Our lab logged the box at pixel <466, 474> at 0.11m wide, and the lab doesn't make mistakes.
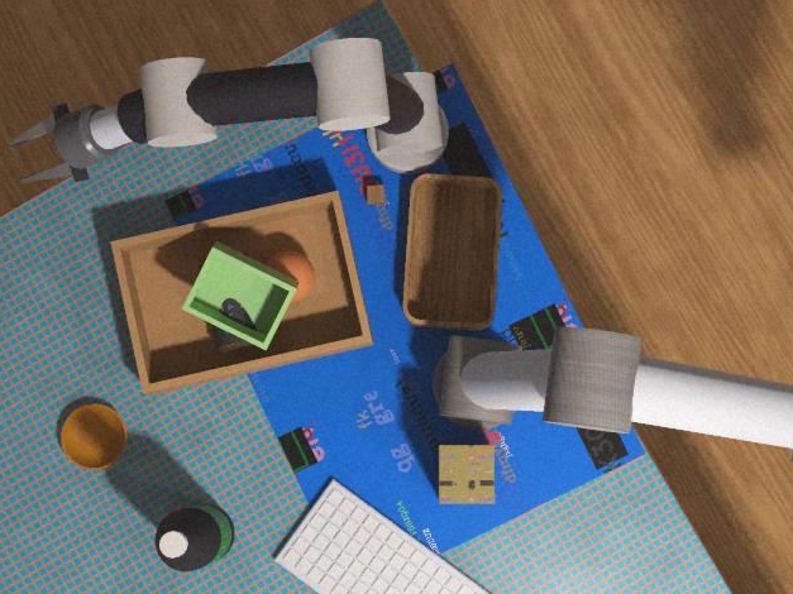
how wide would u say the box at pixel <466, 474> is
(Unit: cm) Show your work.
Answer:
Actual size ≈ 11.0 cm (as stated)
There's nothing to calculate: the width is 11.0 cm.
